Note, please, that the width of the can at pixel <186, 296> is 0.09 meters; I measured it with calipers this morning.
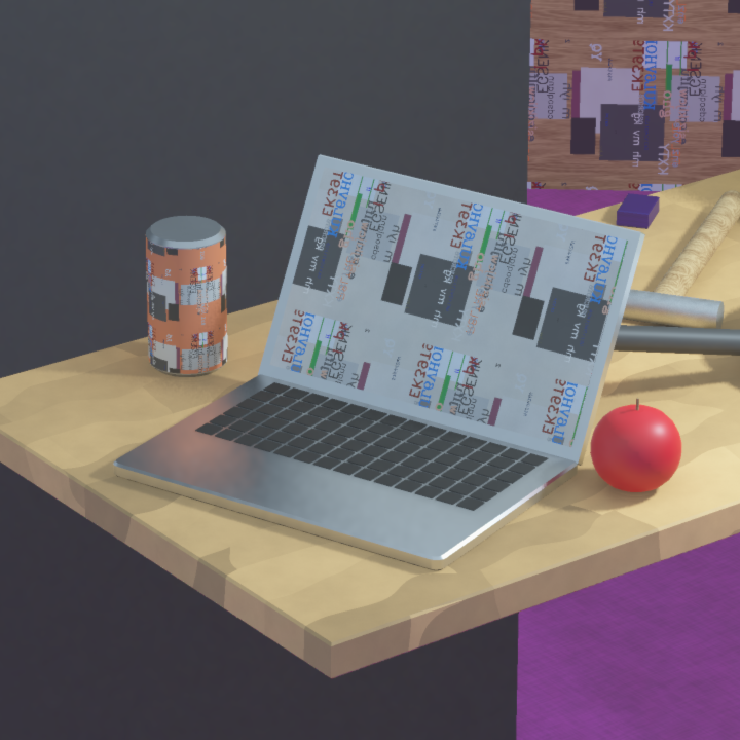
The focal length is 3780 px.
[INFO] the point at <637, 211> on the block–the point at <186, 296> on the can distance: 0.73 meters
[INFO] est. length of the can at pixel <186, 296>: 0.18 meters
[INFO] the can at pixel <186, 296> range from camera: 4.29 meters
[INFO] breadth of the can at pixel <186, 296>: 0.09 meters
